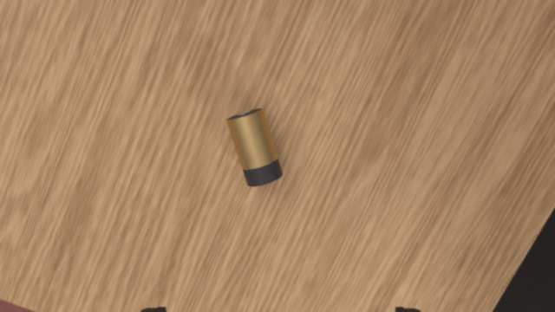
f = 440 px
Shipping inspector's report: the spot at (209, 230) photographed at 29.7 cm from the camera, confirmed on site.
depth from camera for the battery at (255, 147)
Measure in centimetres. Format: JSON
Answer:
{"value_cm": 26.1}
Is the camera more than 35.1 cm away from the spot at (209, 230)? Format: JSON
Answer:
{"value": false}
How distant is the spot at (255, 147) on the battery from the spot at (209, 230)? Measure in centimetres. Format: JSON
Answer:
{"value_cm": 7.4}
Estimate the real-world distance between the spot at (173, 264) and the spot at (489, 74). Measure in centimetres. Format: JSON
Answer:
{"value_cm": 24.4}
